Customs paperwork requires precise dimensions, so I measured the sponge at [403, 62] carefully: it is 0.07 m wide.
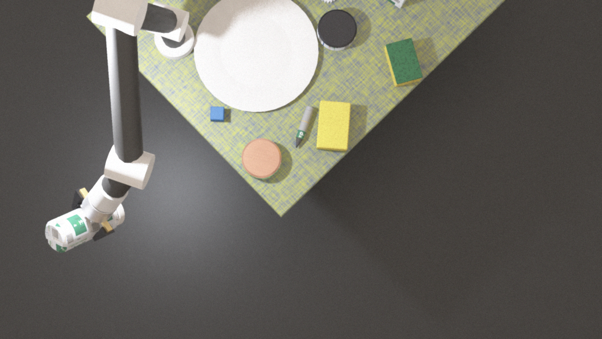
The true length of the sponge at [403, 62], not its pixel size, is 0.11 m.
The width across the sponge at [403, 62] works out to 0.07 m.
